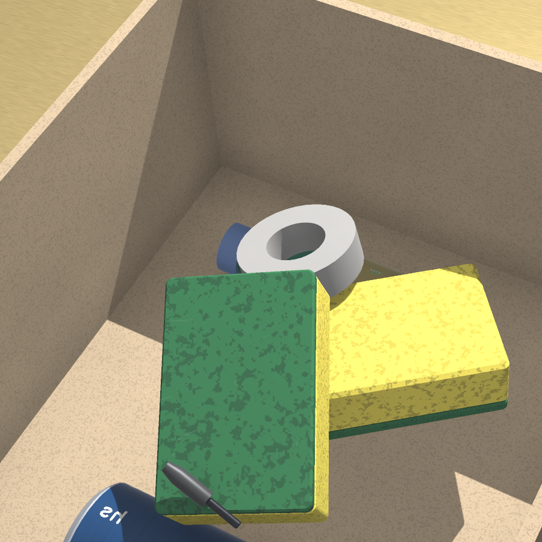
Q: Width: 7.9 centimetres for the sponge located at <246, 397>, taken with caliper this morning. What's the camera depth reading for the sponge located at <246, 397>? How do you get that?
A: Physical size = 7.9 cm (as stated)
Edges: (160, 396), (329, 397)
Size in pixels = sqrt((329 - 160)^2 + (397 - 396)^2) = 169 px
Focal length: about 1300 px
Distance = focal length * physical size / size in pixels = 1300 * 7.9 / 169 = 60.8 cm
